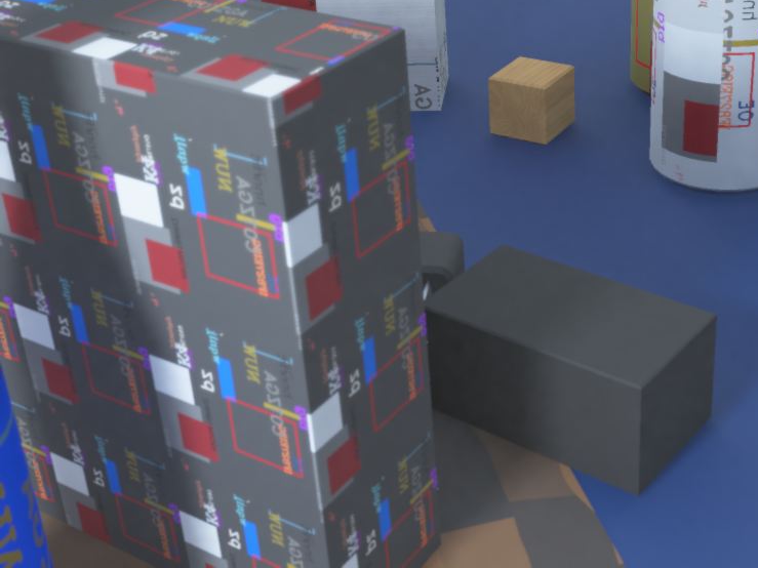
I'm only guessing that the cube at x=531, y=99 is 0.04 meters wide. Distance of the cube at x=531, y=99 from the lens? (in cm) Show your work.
Physical size: about 4.7 cm
Opposite edges: (489, 100), (573, 100)
Apparent size = 573 - 489 = 84 px
Focal length: about 1260 px
Distance = focal length * physical size / apparent size = 1260 * 4.7 / 84 = 70.5 cm
